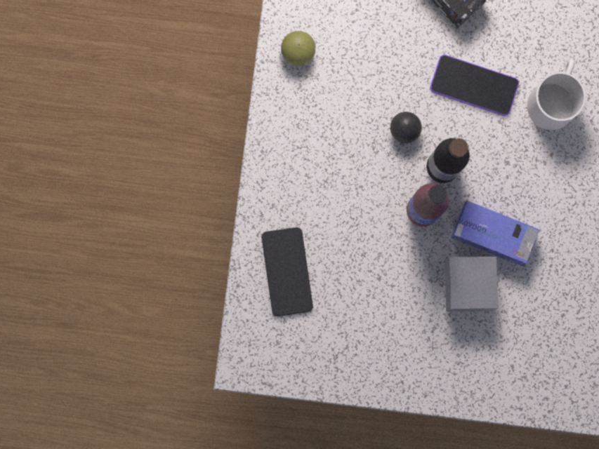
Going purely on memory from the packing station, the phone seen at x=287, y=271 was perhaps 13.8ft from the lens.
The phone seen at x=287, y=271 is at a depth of 10.1ft.
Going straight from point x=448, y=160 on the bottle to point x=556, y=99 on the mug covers 1ft.
